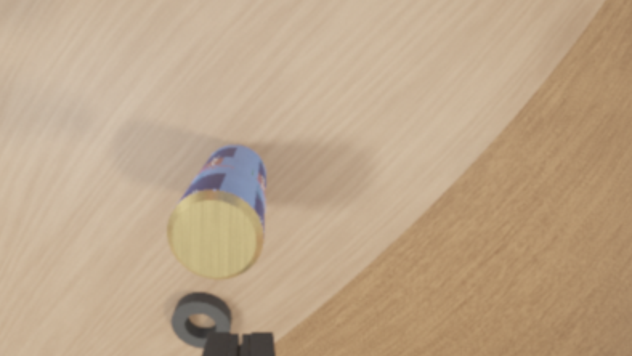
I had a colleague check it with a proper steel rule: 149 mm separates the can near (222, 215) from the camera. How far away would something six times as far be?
It works out to 894 mm.
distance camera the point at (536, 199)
The depth is 886 mm.
